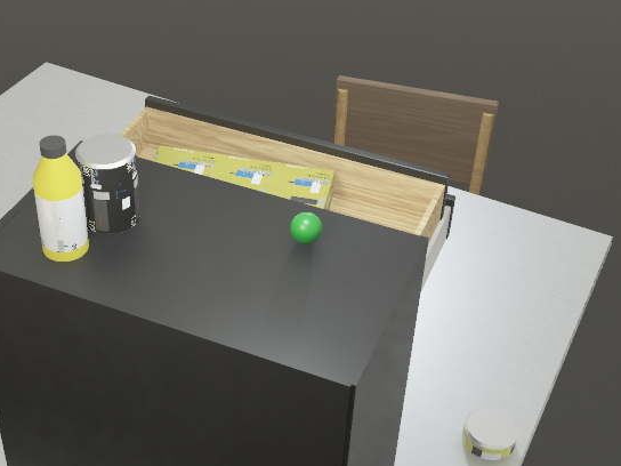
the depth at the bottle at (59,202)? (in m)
1.22 m
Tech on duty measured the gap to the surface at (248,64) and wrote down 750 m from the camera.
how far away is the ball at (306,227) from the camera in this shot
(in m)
1.3 m
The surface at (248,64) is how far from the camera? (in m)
I think there's been a mix-up: it looks like 4.44 m, not 750 m.
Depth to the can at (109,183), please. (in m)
1.27 m
